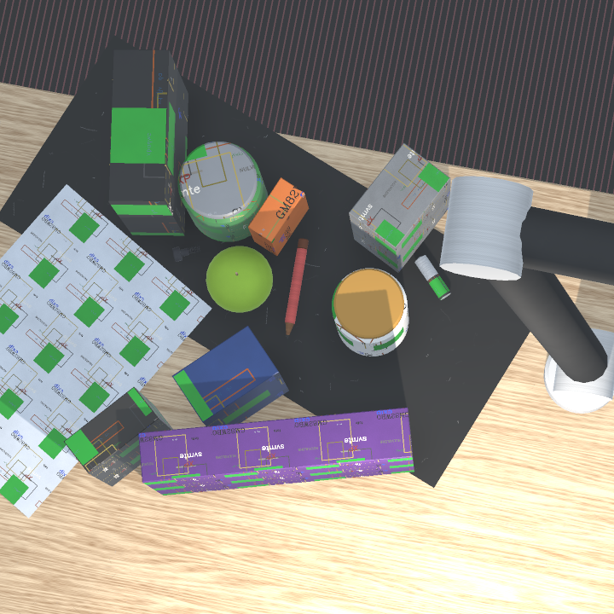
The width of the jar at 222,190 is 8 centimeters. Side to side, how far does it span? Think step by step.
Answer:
Actual size ≈ 8.0 cm (your figure)
There's nothing to calculate: the width is 8.0 cm.
